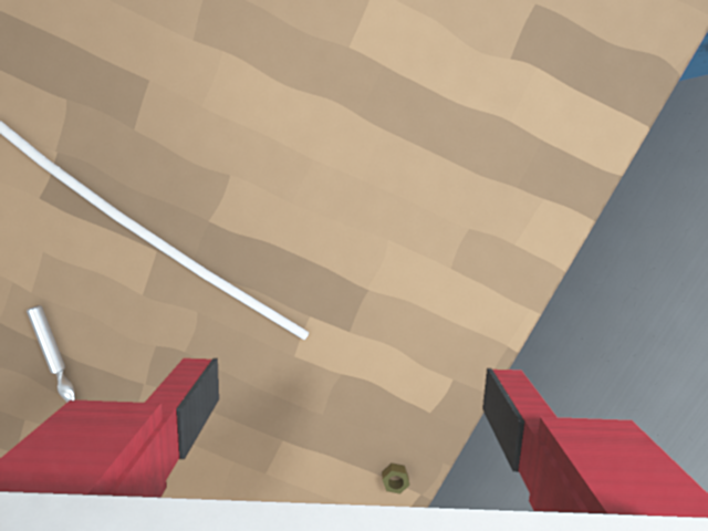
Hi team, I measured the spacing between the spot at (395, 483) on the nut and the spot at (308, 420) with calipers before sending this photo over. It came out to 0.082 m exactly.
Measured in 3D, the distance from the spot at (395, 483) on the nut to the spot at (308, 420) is 0.082 m.
